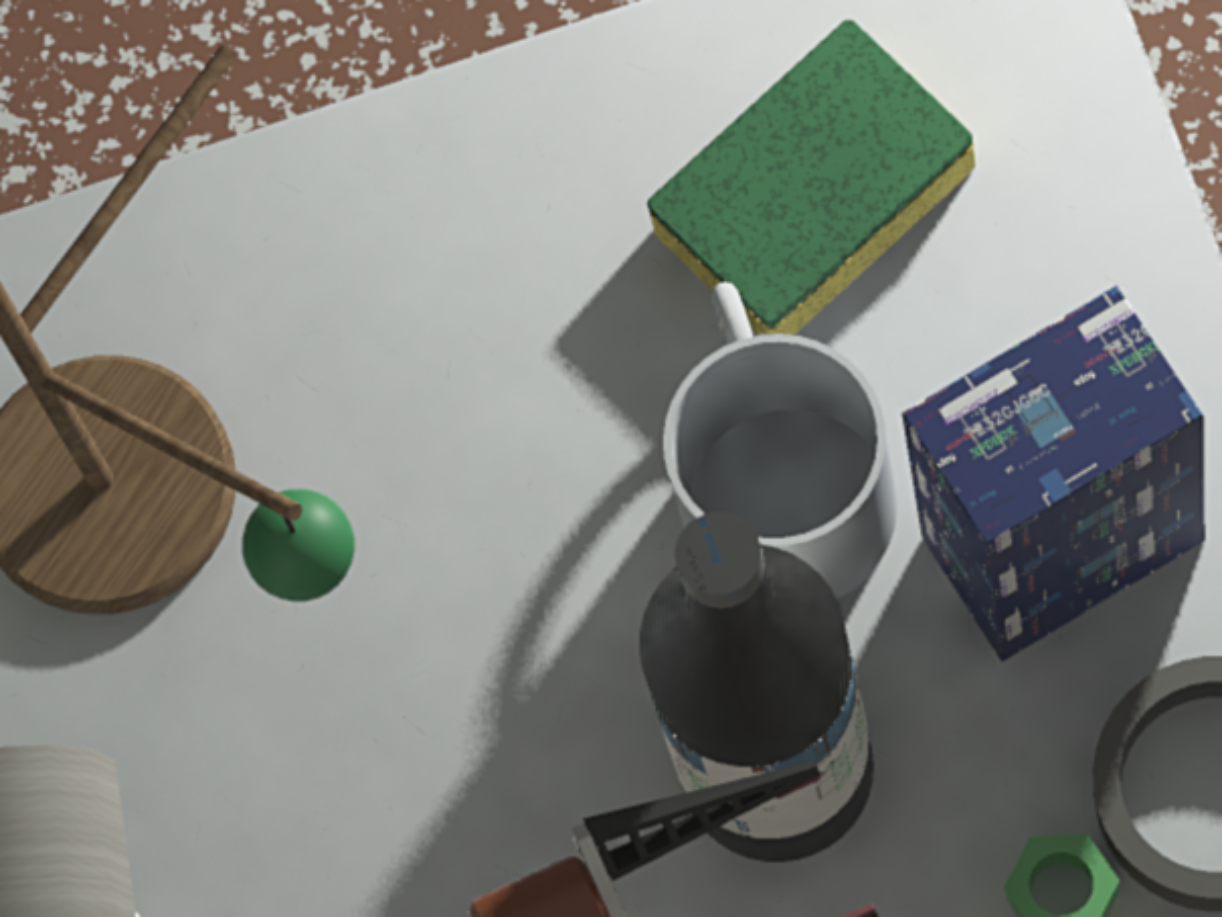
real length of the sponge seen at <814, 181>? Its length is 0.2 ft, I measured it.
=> 0.2 ft.
